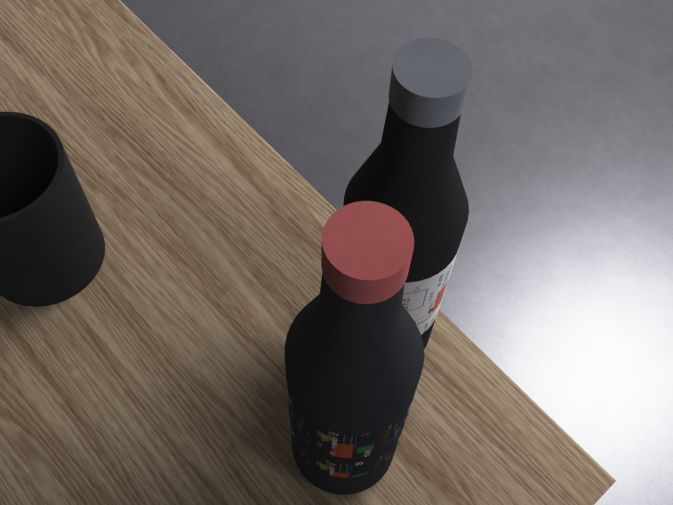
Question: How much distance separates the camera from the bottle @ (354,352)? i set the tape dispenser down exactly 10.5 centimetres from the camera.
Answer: Close to 29.1 centimetres.

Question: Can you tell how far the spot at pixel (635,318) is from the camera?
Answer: About 129.9 centimetres from the camera.

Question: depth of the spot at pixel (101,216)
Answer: 52.4 centimetres.

